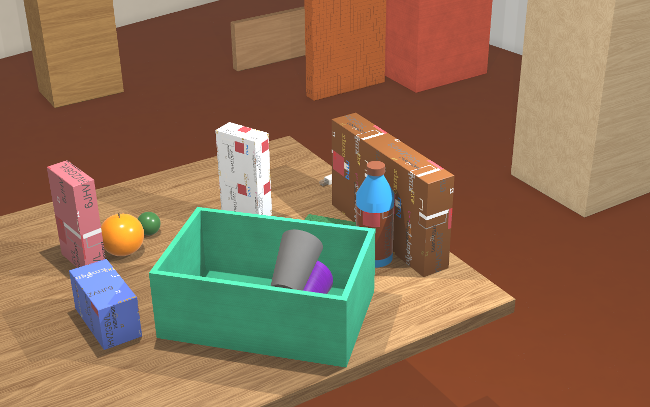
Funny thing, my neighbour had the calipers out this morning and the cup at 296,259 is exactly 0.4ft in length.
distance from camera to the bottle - 6.9ft
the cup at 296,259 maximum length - 0.4ft
